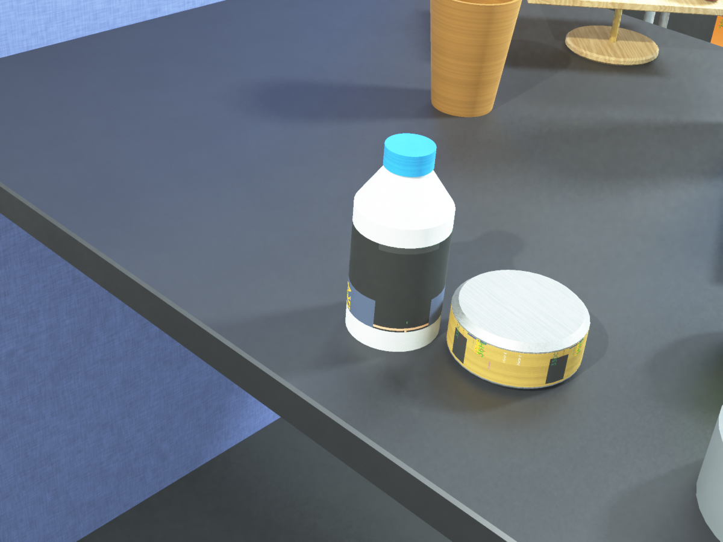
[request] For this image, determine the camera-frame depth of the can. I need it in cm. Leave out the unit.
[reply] 61.9
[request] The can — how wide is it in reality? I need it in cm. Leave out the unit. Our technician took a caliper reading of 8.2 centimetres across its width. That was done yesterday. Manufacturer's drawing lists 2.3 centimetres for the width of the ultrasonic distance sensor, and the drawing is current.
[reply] 8.2
